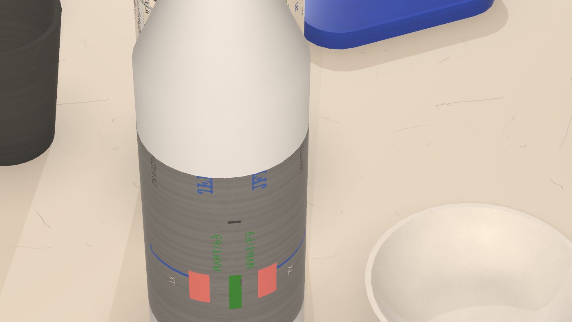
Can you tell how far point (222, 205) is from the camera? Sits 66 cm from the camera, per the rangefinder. 66 cm
